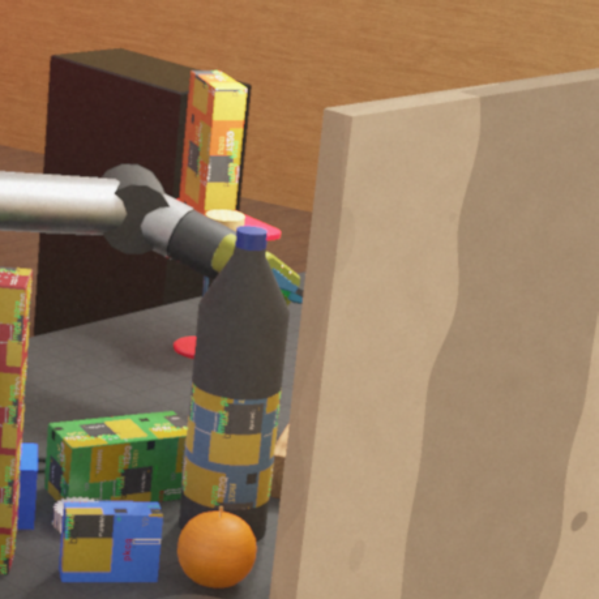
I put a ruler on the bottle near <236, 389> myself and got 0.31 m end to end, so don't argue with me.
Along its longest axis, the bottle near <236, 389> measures 0.31 m.
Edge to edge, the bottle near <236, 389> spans 0.1 m.
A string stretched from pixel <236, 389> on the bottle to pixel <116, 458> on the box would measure 0.19 m.
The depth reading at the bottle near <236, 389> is 1.9 m.
